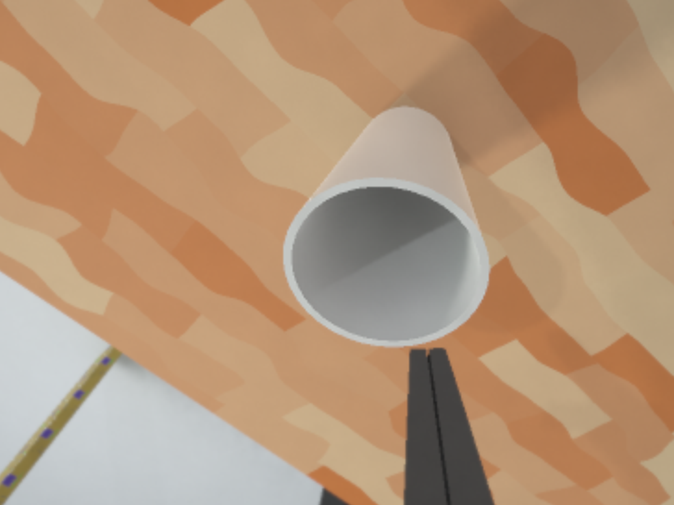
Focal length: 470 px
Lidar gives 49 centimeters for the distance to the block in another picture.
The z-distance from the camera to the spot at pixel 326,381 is 36.7 centimeters.
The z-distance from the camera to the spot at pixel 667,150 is 22 centimeters.
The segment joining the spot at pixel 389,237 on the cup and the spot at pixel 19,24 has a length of 22.1 centimeters.
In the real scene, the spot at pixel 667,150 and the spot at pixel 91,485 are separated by 274.1 centimeters, point to point.
